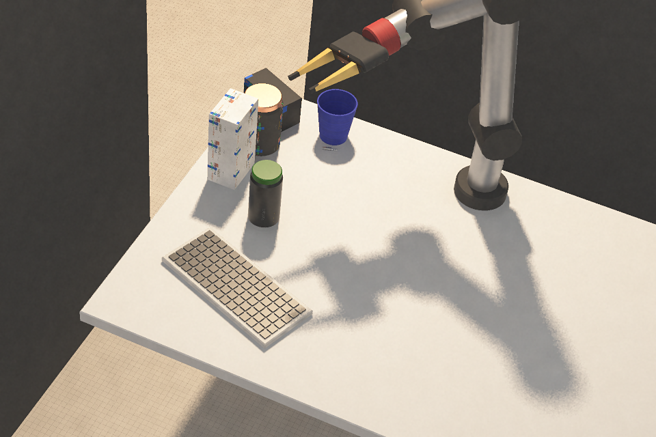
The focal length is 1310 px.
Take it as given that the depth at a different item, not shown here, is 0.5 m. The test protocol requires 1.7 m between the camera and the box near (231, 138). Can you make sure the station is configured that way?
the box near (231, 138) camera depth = 2.7 m.
